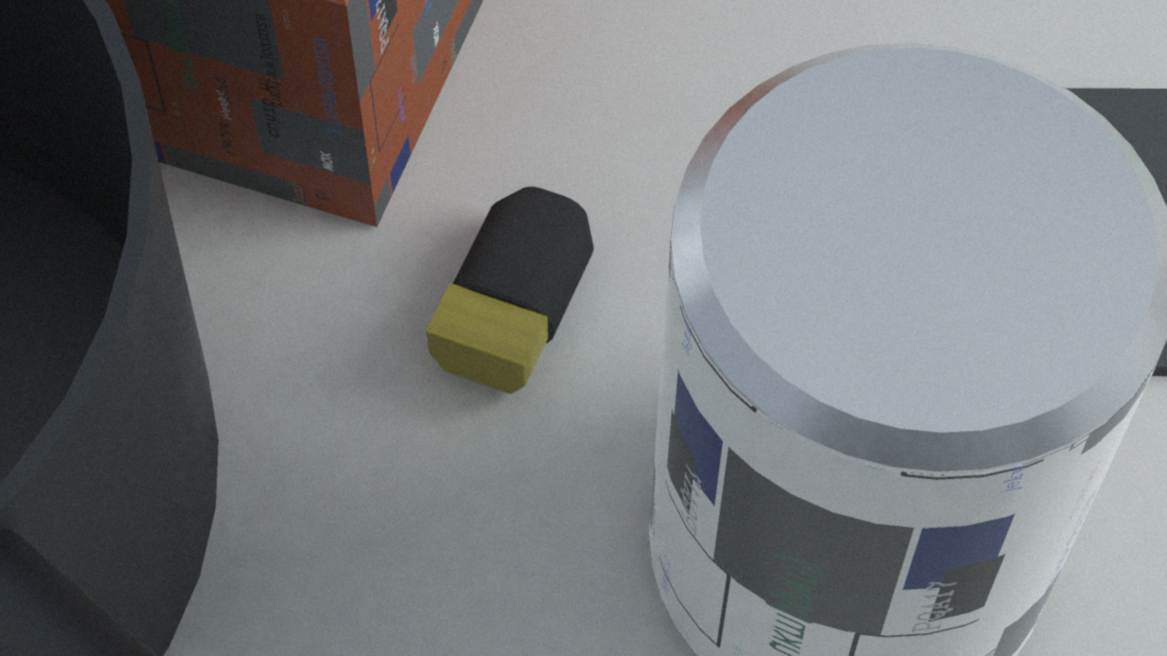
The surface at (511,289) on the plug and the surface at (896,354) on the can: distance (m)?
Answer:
0.129m.
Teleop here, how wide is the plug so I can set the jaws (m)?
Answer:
0.022m.
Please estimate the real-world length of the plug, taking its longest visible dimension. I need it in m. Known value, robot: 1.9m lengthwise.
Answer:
That 1.9m doesn't fit this picture. I'd estimate 0.041m.
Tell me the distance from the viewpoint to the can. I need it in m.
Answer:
0.31m.
